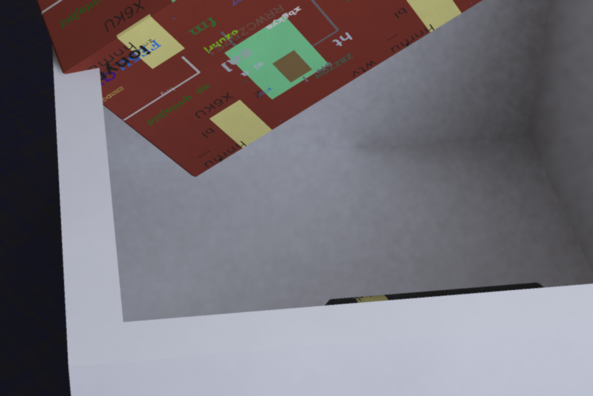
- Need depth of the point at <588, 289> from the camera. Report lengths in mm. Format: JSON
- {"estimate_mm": 385}
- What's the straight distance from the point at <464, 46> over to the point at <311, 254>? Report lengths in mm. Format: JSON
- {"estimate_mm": 137}
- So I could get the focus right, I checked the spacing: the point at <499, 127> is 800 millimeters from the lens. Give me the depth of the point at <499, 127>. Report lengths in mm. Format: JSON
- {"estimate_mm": 800}
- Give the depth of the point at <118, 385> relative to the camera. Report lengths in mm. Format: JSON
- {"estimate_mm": 363}
